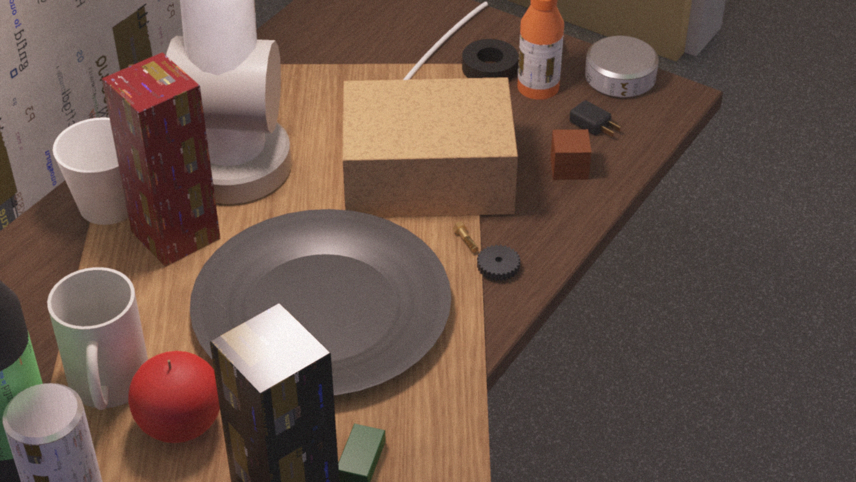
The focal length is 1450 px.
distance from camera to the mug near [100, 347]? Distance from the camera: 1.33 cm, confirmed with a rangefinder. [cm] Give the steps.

1.33 cm can't be right, so I'll go by the picture.
Physical span ≈ 7.6 cm
Edge pixels: (58, 348), (141, 327)
Span in the image = √((141 - 58)² + (348 - 327)²) = 86 px
Distance from the camera = focal length × physical span / span in the image = 1450 × 7.6 / 86 = 128.1 cm
